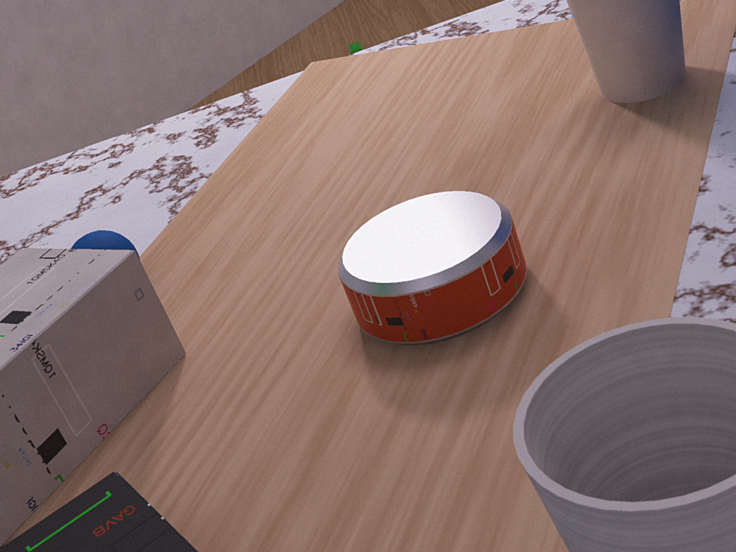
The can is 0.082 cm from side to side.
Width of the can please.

Roughly 0.082 m. The 0.082 cm figure must have the wrong number or unit.

